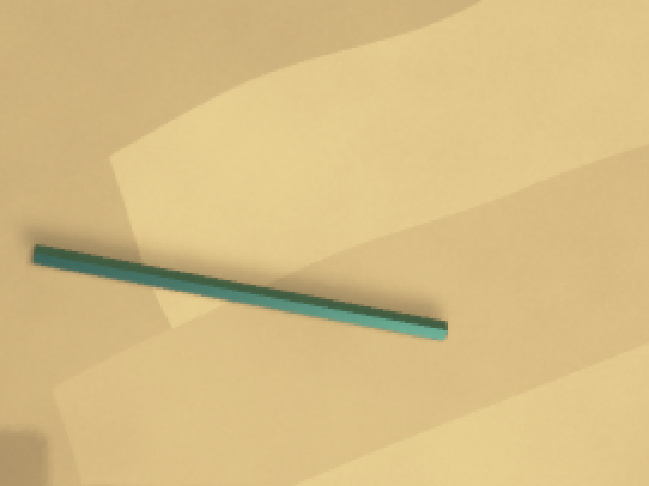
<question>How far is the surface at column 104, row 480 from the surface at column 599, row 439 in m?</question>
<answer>0.089 m</answer>
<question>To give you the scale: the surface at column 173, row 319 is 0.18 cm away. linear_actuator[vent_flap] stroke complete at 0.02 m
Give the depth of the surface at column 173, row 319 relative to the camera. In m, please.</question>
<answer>About 0.177 m, going by the photo. Is 0.18 cm a typo?</answer>
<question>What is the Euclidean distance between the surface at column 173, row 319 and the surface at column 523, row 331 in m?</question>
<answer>0.06 m</answer>
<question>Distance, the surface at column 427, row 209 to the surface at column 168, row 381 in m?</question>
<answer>0.054 m</answer>
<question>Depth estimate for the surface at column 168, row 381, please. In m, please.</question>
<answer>0.181 m</answer>
